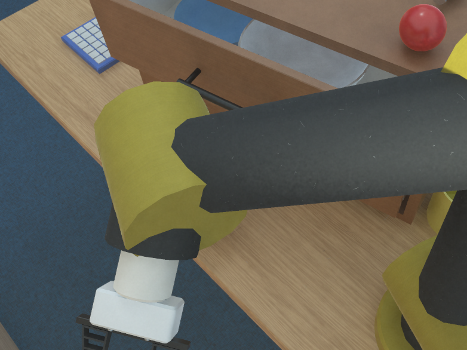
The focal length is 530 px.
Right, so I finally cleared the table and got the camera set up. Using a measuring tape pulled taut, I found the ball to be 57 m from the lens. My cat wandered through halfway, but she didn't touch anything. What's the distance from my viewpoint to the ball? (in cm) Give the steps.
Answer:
57 m can't be right, so I'll go by the picture.
Actual size ≈ 4.9 cm
Endpoints: (399, 27), (446, 27)
Size in pixels = 446 - 399 = 47 px
Depth = focal length · actual size / size in pixels = 530 · 4.9 / 47 = 55.3 cm
